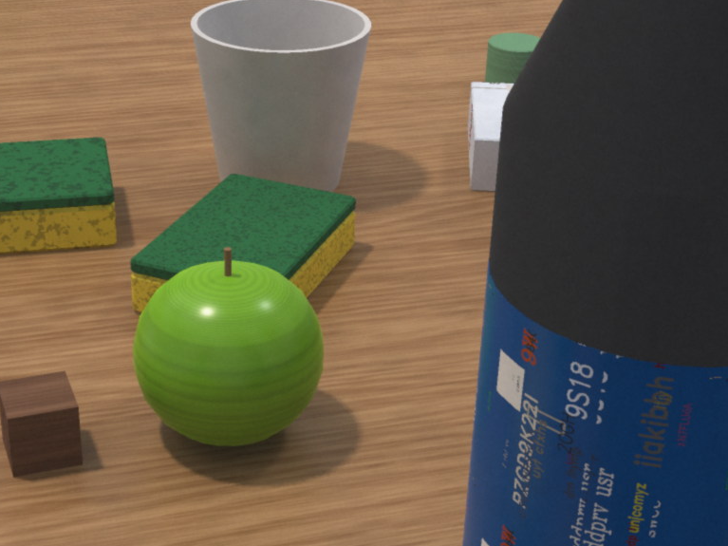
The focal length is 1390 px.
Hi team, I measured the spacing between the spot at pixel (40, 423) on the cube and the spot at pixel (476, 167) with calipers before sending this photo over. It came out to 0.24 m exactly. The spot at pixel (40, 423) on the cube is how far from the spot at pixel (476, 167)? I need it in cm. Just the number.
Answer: 24
